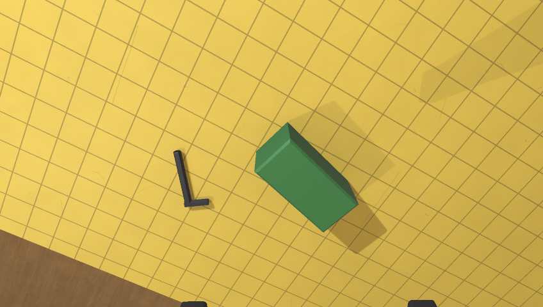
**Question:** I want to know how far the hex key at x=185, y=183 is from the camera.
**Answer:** It's 243mm away.

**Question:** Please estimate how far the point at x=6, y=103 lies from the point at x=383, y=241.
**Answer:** Just about 285mm.

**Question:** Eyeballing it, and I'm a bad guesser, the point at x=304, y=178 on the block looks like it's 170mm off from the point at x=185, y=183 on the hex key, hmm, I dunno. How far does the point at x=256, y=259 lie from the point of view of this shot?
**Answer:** The point at x=256, y=259 sits about 275mm away.

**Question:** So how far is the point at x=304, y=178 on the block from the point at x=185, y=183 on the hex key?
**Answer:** It's about 89mm.

